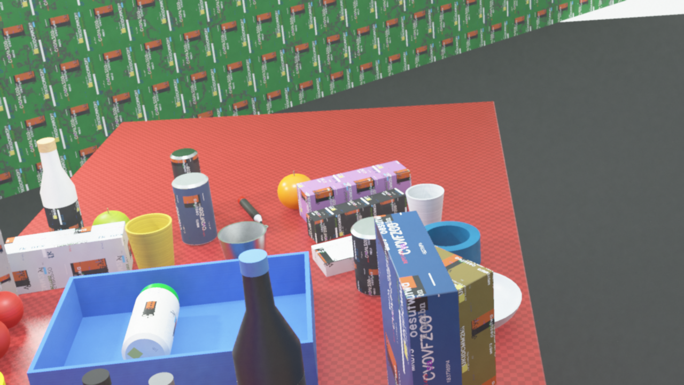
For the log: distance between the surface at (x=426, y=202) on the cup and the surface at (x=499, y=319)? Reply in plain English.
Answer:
Estimated: 35 centimeters.
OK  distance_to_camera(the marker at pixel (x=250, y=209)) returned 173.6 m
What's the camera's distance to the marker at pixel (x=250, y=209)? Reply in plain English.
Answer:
Roughly 173.6 centimeters. The 173.6 m figure must have the wrong number or unit.
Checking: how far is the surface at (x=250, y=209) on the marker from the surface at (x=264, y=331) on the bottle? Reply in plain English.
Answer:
The distance is about 79.5 centimeters.
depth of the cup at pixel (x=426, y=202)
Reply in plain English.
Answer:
Somewhere near 156.4 centimeters.
